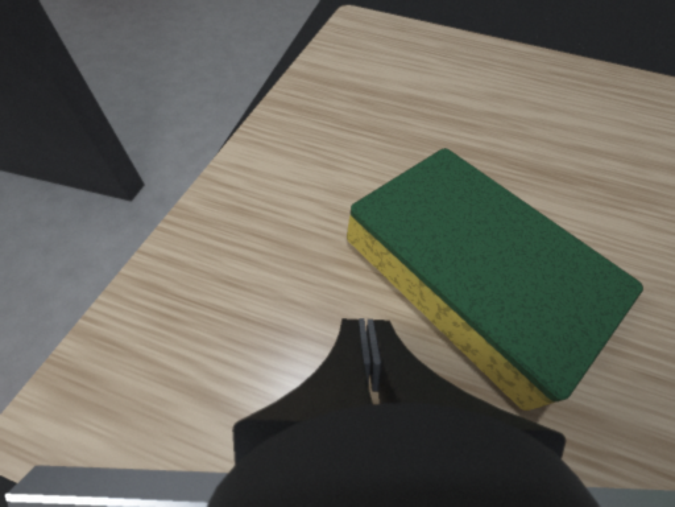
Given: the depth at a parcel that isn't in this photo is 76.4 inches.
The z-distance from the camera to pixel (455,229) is 5.9 inches.
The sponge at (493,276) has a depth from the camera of 5.4 inches.
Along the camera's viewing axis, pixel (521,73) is 11.2 inches out.
